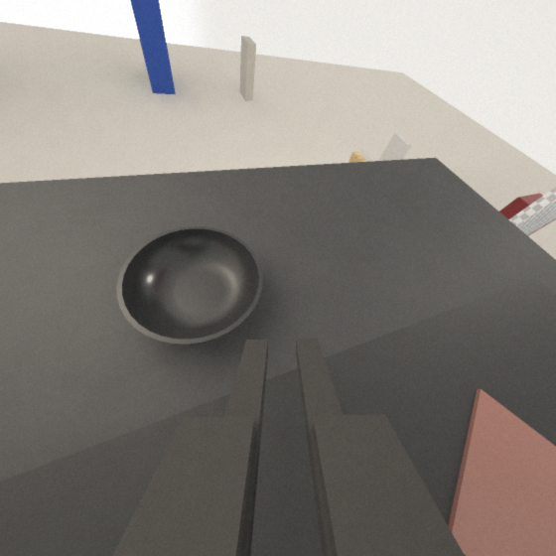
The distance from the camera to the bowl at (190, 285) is 18.3 cm.
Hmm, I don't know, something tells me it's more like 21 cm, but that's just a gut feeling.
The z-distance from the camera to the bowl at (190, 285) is 18.3 cm.
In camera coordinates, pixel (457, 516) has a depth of 13.4 cm.
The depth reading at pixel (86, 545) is 10.6 cm.
